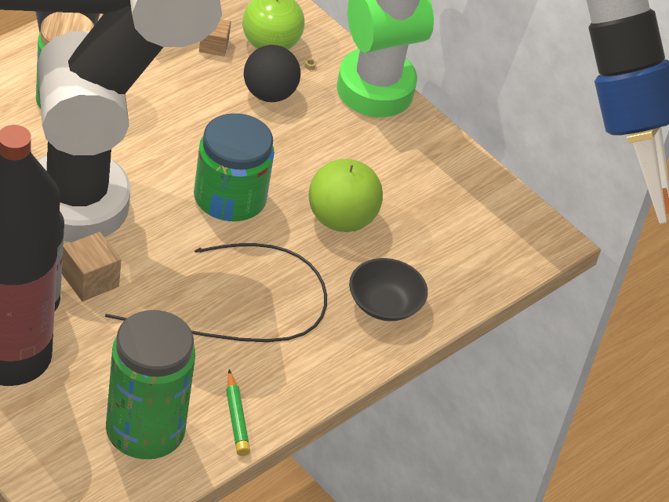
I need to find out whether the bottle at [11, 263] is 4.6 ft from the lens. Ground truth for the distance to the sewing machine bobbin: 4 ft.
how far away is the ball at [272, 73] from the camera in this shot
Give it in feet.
7.5 ft
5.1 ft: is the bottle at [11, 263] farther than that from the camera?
yes
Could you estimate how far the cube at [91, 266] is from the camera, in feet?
6.8 ft
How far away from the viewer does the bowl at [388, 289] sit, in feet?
7.1 ft
